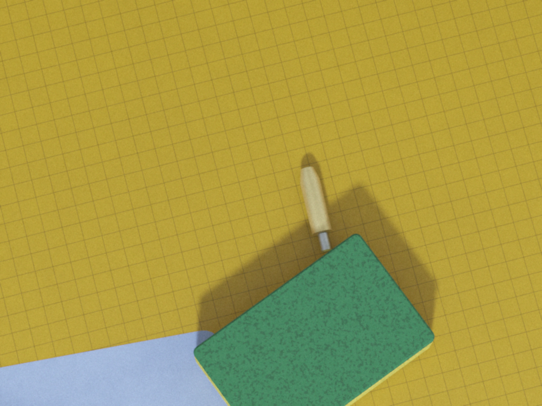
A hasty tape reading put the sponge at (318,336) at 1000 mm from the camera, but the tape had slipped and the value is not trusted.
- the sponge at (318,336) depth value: 1138 mm
